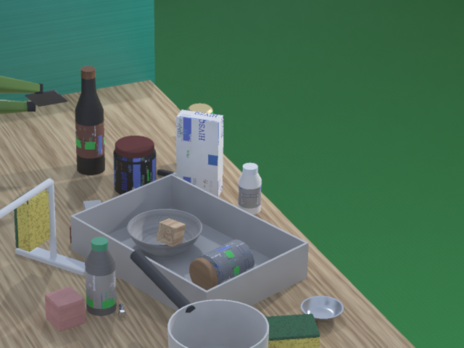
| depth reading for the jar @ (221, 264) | 2.9 meters |
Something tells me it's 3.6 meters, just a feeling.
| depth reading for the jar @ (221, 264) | 2.9 meters |
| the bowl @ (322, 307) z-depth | 2.9 meters |
